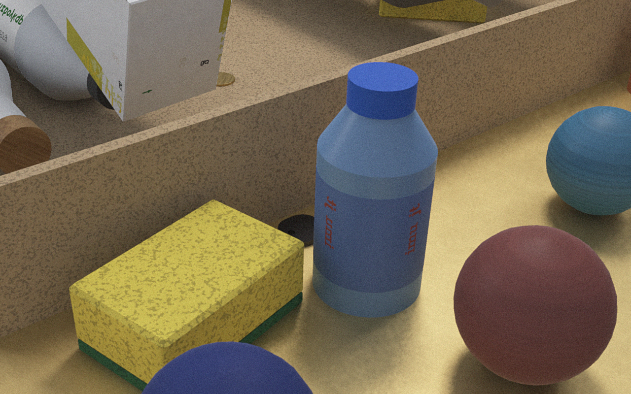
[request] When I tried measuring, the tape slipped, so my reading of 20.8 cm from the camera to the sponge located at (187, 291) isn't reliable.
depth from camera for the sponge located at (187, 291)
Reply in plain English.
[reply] The sponge located at (187, 291) is at a depth of 34.3 cm.
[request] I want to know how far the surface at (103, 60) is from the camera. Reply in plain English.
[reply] Seen from the camera, the surface at (103, 60) lies at a depth of 46.4 cm.
